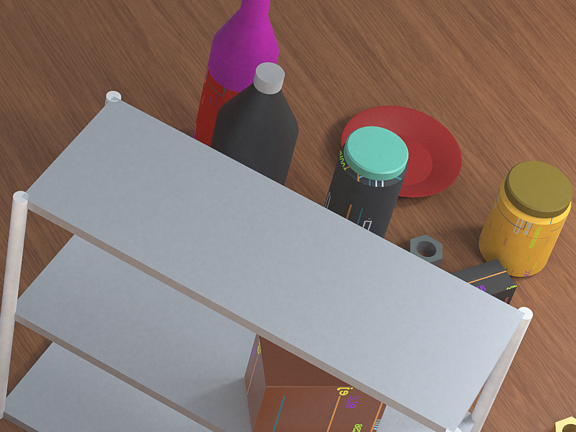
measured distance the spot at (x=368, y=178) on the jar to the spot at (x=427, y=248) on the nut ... 0.16 m
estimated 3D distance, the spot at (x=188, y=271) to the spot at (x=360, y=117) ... 0.68 m
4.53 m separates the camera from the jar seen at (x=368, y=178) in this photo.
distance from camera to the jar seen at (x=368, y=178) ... 4.53 m
